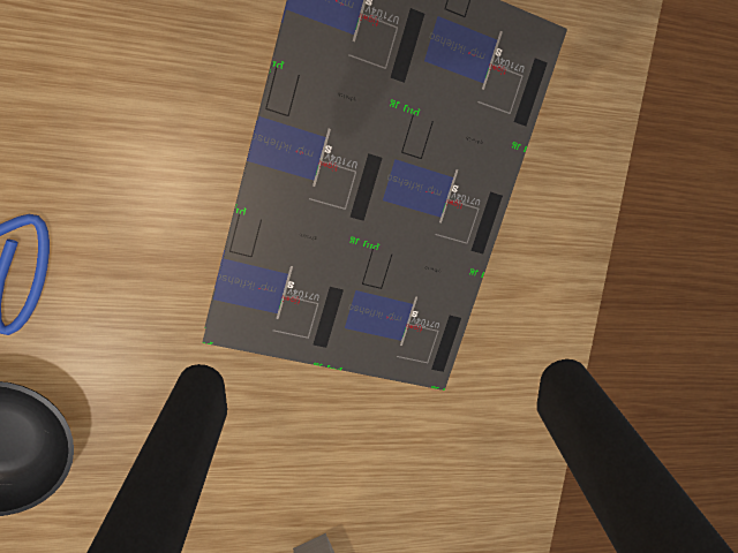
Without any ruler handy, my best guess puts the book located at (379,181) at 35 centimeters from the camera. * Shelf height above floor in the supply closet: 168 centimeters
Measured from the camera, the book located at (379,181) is 31 centimeters away.
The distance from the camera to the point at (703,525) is 10 centimeters.
